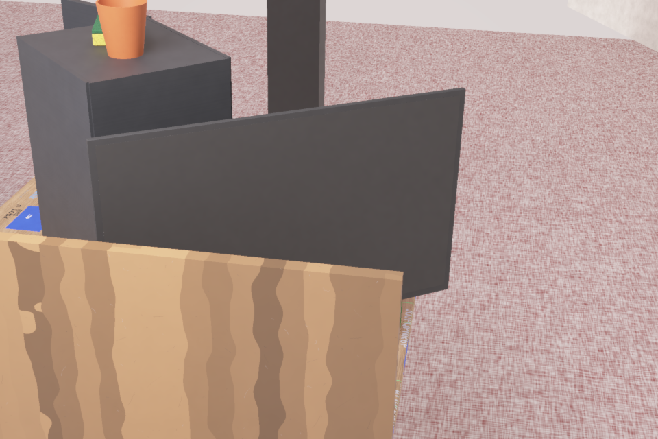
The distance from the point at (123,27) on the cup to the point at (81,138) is 0.17 meters.
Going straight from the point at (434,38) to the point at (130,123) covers 4.66 meters.
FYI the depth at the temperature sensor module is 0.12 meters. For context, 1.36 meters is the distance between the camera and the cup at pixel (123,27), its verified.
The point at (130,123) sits 1.34 meters from the camera.
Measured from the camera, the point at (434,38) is 5.81 meters away.
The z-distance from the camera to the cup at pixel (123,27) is 1.36 meters.
